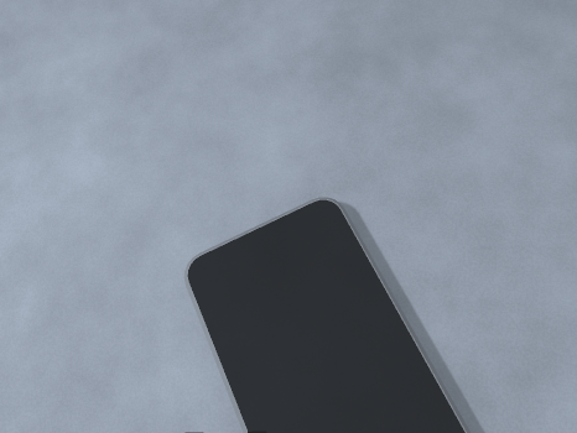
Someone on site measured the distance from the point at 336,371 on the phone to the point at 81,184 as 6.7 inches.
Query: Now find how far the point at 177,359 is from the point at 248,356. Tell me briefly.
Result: The point at 248,356 and the point at 177,359 are 1.4 inches apart.
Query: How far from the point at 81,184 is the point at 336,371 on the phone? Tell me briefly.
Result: The point at 336,371 on the phone and the point at 81,184 are 6.7 inches apart.
